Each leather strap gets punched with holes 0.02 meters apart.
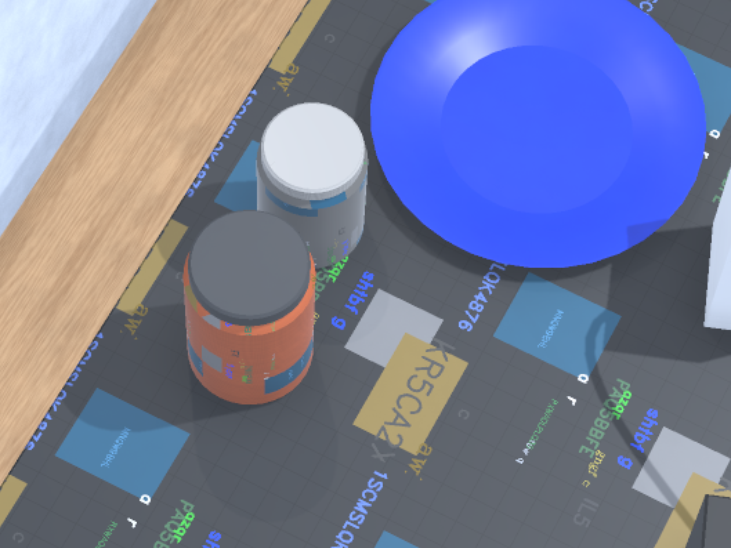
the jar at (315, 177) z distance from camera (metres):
1.93
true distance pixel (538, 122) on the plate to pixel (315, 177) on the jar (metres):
0.23
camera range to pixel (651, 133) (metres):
2.08
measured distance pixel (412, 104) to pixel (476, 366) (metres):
0.22
